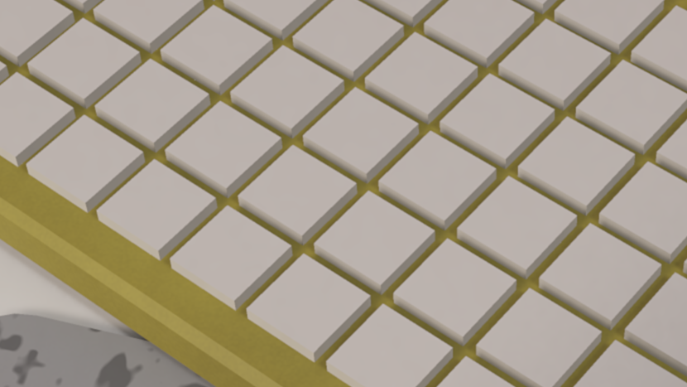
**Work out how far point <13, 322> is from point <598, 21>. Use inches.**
5.2 inches

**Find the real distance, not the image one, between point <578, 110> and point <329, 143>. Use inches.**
1.9 inches

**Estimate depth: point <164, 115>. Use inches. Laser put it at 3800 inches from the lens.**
It looks closer to 15.4 inches, so I'd double-check that 3800 inches.

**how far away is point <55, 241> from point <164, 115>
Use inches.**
1.3 inches

